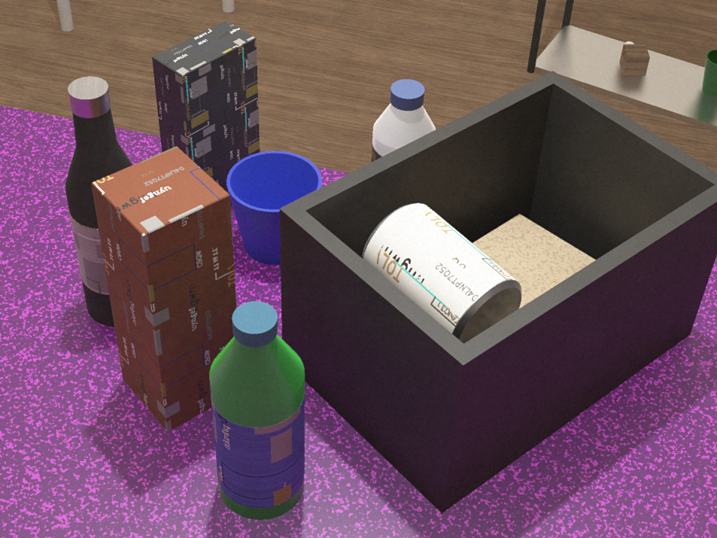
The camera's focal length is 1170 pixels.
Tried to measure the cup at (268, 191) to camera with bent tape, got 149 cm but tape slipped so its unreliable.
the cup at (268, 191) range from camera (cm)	110
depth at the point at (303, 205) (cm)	88
